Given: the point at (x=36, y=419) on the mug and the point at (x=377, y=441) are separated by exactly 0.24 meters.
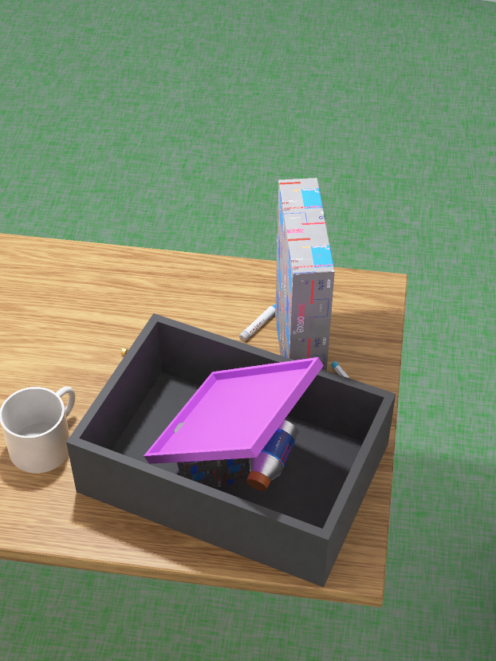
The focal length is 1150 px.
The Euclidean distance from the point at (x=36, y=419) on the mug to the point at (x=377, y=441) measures 0.24 meters.
